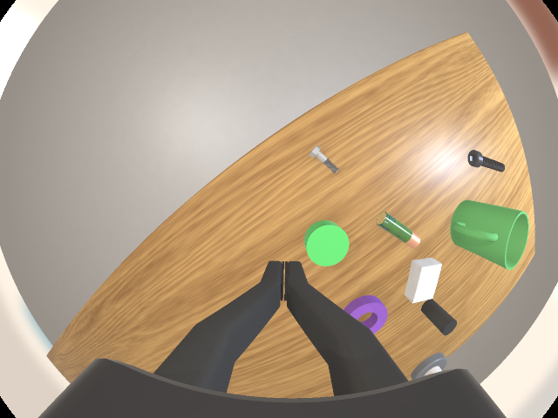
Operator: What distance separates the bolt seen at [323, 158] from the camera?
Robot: approx. 21.2 centimetres
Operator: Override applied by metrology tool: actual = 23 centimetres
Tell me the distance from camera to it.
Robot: 23 centimetres
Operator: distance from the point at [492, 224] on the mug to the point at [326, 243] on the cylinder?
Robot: approx. 23 centimetres
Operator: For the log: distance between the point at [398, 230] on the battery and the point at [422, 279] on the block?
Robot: approx. 9.2 centimetres
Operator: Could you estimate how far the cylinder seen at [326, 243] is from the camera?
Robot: approx. 23 centimetres
